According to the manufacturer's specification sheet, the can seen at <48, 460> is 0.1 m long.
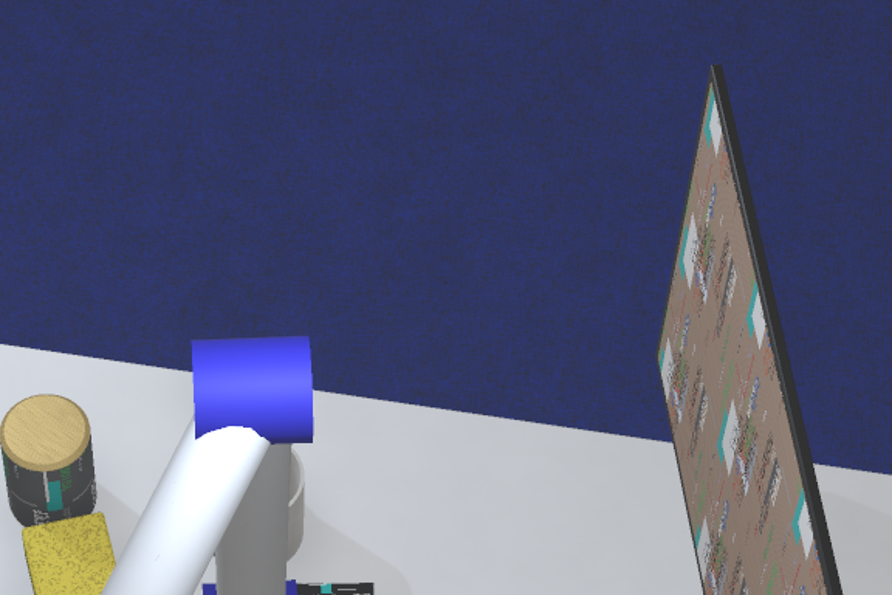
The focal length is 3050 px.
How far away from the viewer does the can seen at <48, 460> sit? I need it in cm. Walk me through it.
True size = 10.0 cm (your figure)
Edges: (39, 396), (57, 520)
Size in pixels = √((57 − 39)² + (520 − 396)²) = 125 px
Distance from the camera = focal length × true size / size in pixels = 3050 × 10.0 / 125 = 244.0 cm
